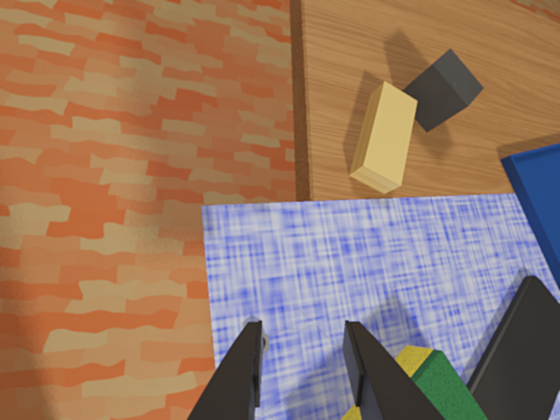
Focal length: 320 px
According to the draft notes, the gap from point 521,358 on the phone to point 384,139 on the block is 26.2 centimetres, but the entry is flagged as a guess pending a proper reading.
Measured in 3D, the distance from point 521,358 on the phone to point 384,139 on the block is 20.1 centimetres.
